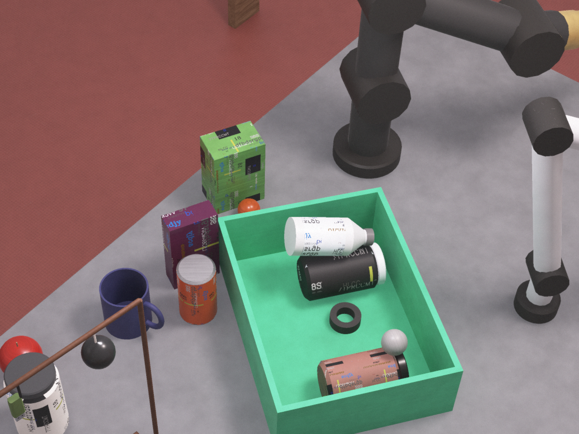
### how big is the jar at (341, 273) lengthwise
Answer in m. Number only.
0.15

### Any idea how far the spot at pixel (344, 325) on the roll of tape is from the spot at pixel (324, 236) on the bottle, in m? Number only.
0.16

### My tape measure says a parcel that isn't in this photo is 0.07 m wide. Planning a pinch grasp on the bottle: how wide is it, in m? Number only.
0.06

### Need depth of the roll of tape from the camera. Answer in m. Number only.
1.86

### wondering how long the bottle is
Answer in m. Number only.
0.16

